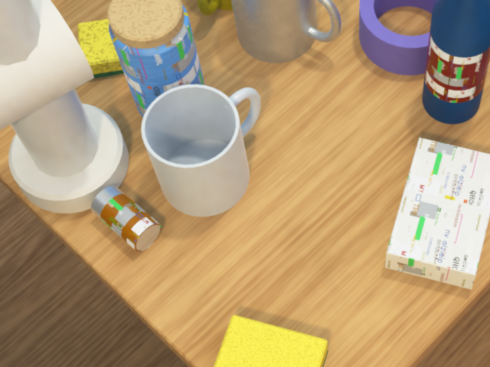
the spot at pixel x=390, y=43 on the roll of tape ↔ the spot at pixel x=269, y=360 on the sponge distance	13.4 in
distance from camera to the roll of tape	37.6 in
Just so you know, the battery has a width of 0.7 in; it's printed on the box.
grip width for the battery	0.7 in
